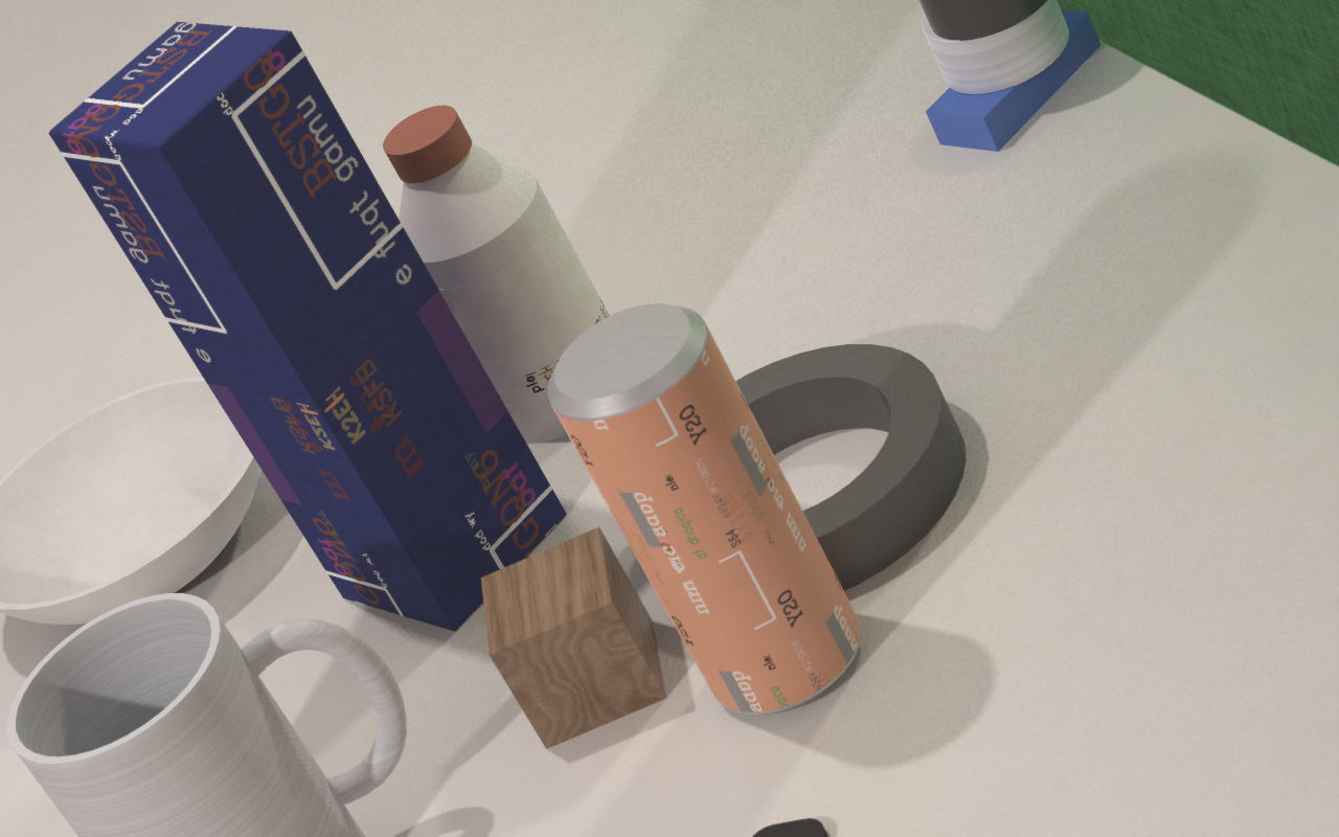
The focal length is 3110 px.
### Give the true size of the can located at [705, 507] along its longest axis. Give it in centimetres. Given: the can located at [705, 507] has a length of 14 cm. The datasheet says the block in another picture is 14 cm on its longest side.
14 cm, going by the figure you gave.

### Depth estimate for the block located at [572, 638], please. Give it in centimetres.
Depth: 101 cm.

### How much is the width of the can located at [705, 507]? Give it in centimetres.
5.2 cm

